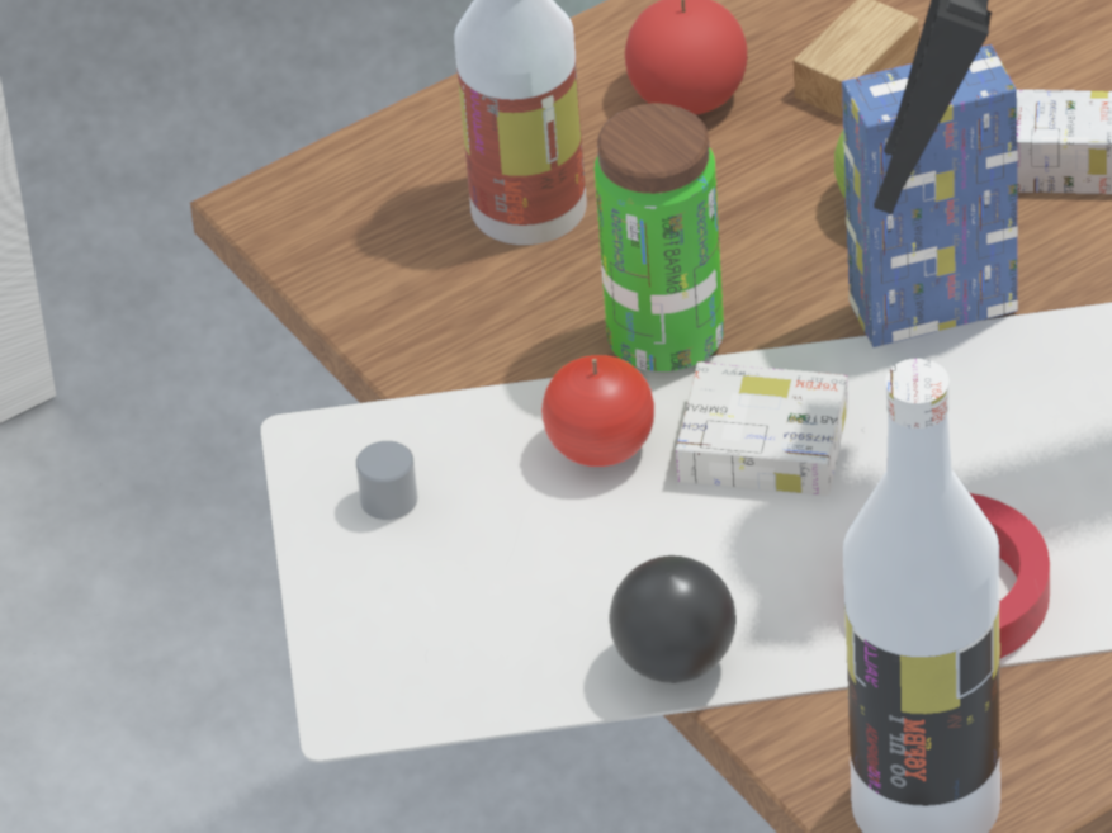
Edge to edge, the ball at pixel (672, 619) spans 0.2 feet.
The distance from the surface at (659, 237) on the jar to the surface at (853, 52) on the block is 0.9 feet.
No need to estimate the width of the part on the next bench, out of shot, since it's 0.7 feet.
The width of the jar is 0.2 feet.
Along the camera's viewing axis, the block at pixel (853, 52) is 10.3 feet out.
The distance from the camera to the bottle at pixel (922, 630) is 8.6 feet.
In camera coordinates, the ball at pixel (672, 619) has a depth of 9.1 feet.
